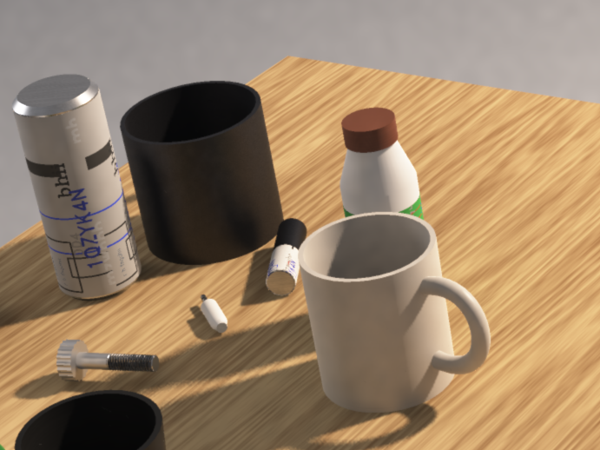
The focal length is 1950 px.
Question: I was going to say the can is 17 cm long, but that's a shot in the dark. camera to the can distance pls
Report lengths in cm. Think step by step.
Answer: Physical span ≈ 14.0 cm
Endpoints: (50, 76), (105, 298)
Apparent span = √((105 - 50)² + (298 - 76)²) = 229 px
Distance = focal length × physical span / apparent span = 1950 × 14.0 / 229 = 119.2 cm
